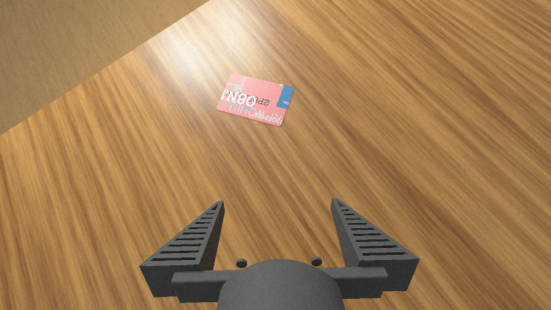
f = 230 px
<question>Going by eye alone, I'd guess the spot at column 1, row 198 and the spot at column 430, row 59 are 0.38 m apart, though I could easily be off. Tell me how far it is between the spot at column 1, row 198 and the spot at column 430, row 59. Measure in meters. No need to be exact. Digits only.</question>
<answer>0.56</answer>
